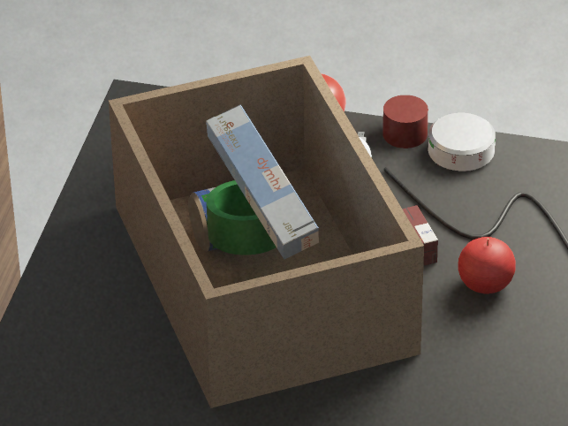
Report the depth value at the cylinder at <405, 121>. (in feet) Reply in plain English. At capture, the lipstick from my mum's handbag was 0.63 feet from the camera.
The distance from the camera to the cylinder at <405, 121> is 10.9 feet.
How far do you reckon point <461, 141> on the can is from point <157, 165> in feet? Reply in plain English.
A straight line from point <461, 141> on the can to point <157, 165> would be 1.3 feet long.
